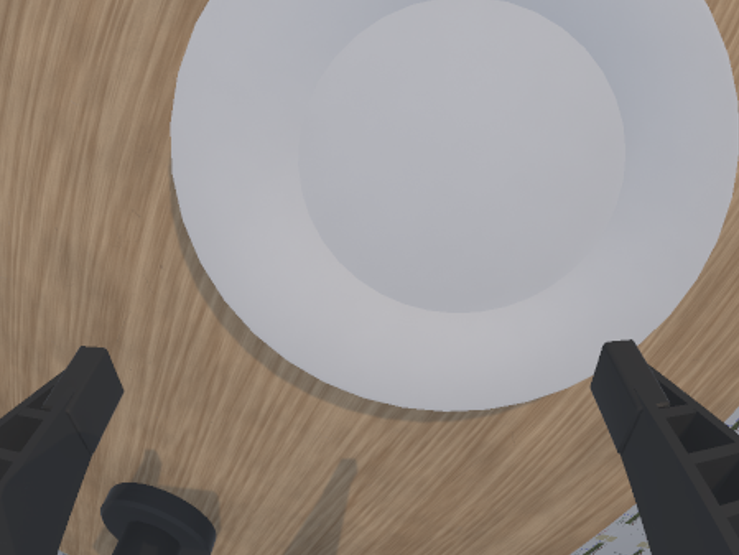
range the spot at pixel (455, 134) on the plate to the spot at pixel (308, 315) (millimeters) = 97
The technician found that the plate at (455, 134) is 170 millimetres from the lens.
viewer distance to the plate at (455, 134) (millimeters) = 170
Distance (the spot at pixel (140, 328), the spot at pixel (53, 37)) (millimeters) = 140
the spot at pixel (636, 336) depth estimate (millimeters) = 194
